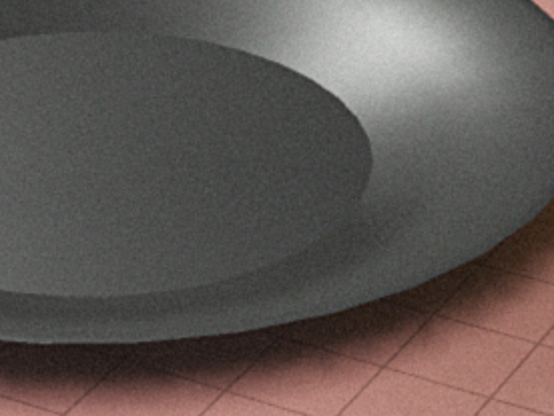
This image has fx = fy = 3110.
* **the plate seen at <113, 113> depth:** 0.59 metres
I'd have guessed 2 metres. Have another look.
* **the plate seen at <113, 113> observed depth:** 0.59 metres
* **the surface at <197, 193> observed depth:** 0.56 metres
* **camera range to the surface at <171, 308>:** 0.51 metres
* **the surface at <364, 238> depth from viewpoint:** 0.54 metres
